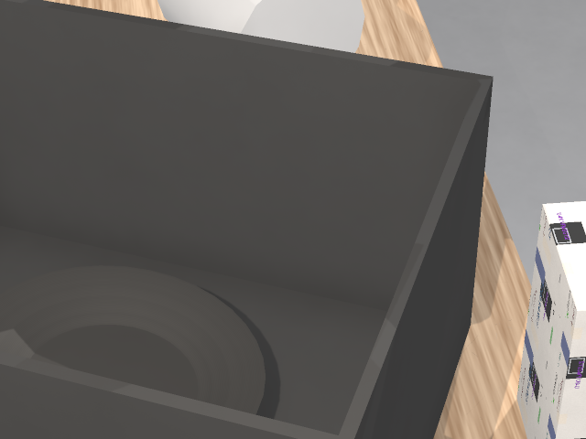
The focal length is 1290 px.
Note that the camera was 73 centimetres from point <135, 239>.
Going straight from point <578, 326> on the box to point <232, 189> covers 22.2 centimetres.
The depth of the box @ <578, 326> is 52.5 centimetres.
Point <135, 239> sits 73 centimetres from the camera.
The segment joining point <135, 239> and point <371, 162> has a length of 16.4 centimetres.
